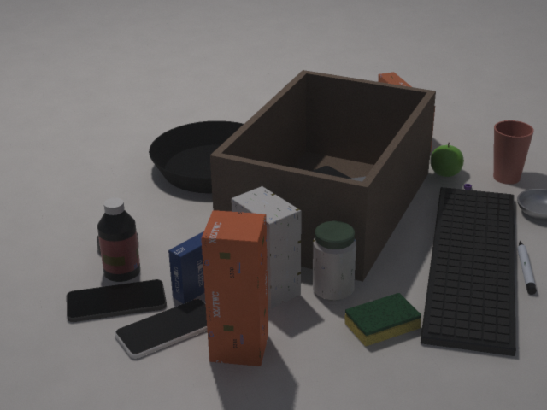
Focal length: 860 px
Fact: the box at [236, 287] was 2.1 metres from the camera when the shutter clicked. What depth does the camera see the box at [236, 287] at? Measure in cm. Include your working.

Distance: about 210.0 cm (as stated)
So the depth is 210.0 cm.
